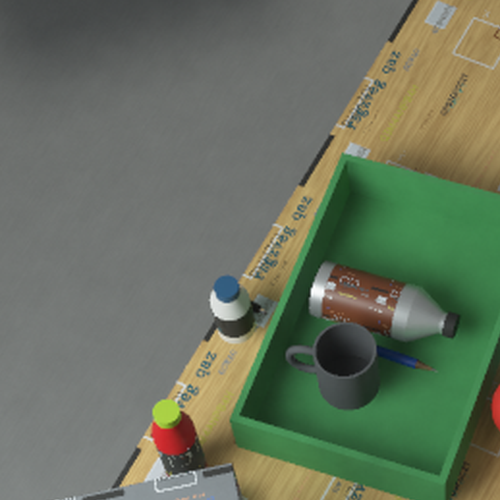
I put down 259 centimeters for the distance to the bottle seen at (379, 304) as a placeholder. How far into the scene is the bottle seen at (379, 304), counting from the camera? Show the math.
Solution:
Actual span: about 17.6 cm
Endpoints: (313, 286), (456, 326)
Span in pixels = sqrt((456 - 313)^2 + (326 - 286)^2) = 148 px
Focal length: about 1840 px
Distance = focal length * actual span / span in pixels = 1840 * 17.6 / 148 = 218.8 cm
